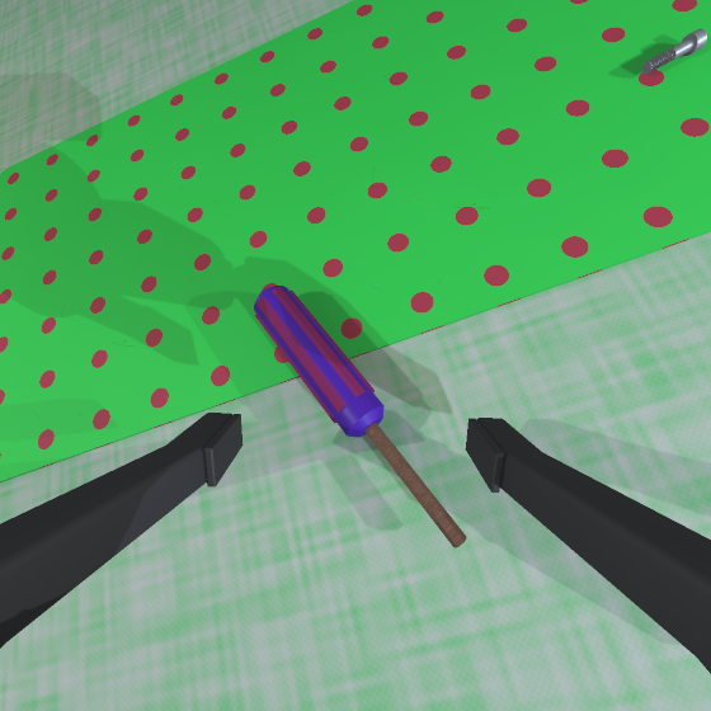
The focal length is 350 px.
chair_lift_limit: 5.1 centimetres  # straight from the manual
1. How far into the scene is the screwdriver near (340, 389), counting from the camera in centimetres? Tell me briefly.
Approximately 12.8 centimetres.
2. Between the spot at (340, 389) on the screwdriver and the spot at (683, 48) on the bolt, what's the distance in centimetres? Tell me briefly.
Roughly 20.6 centimetres in a straight line.
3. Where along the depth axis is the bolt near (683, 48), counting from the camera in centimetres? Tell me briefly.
15 centimetres, roughly.
